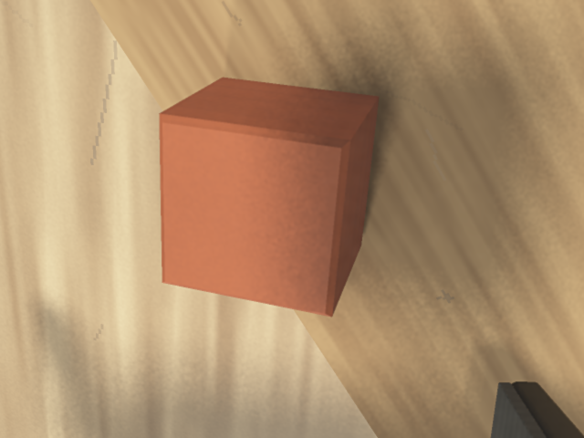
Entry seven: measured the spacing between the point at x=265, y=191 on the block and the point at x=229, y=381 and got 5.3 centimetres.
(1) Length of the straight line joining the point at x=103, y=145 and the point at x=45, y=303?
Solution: 3.5 centimetres
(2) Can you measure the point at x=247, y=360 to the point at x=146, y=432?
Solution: 2.9 centimetres
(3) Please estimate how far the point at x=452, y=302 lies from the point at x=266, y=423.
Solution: 4.2 centimetres
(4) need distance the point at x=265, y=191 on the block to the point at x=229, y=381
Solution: 5.3 centimetres
